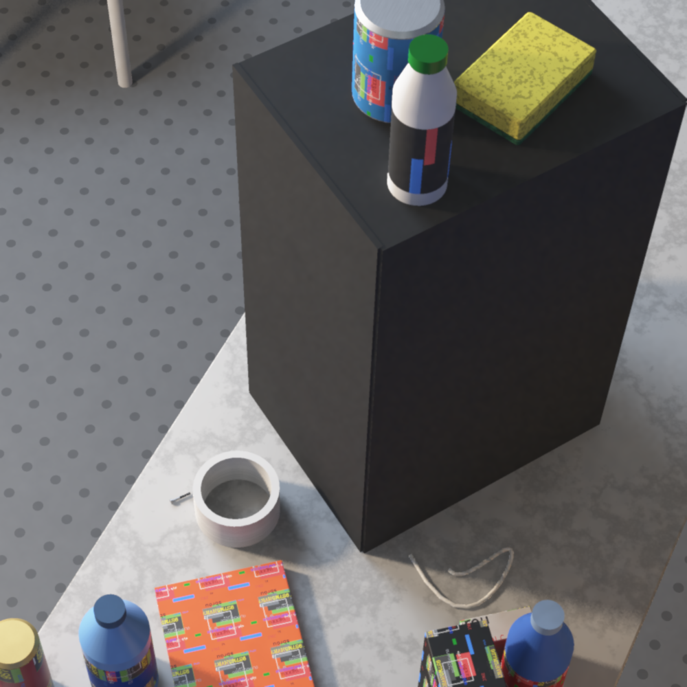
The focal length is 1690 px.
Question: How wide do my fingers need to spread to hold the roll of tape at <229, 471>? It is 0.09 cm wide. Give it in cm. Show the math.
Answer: 0.09 cm can't be right, so I'll go by the picture.
Distance from the camera ~ 180.3 cm
Endpoints: (194, 500), (279, 497)
Size in the image = sqrt((279 - 194)**2 + (500 - 497)**2) = 85 px
Actual size = distance from the camera * size in the image / focal length = 180.3 * 85 / 1690 = 9.1 cm
